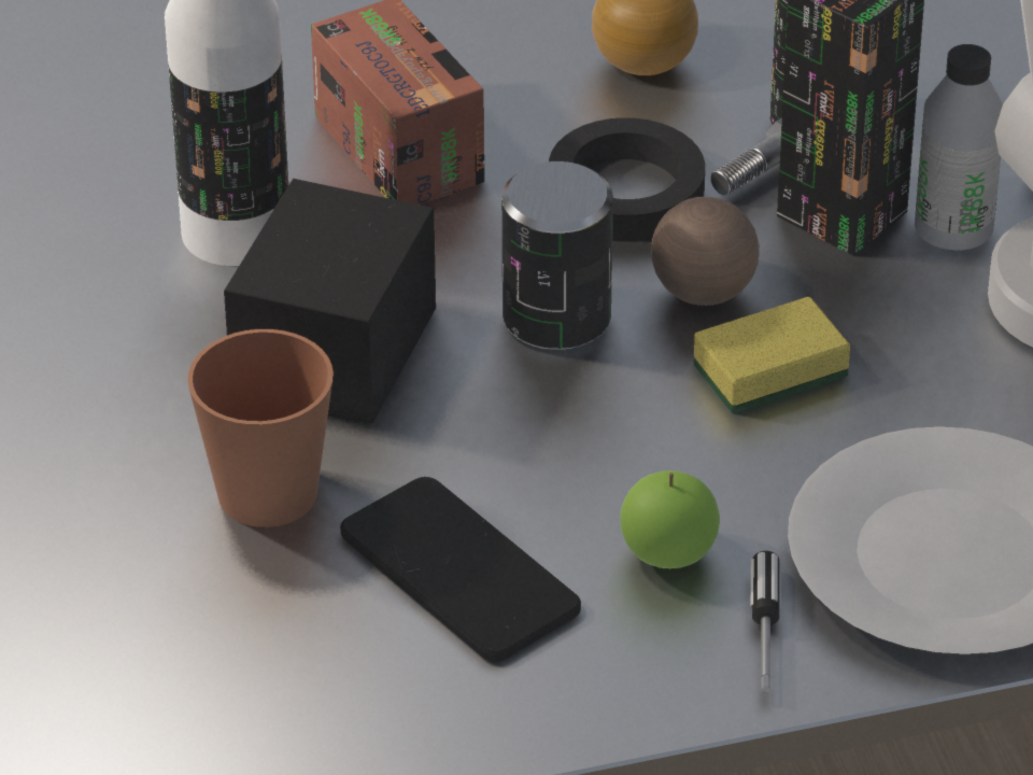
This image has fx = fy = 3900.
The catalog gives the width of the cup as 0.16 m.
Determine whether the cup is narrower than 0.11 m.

no

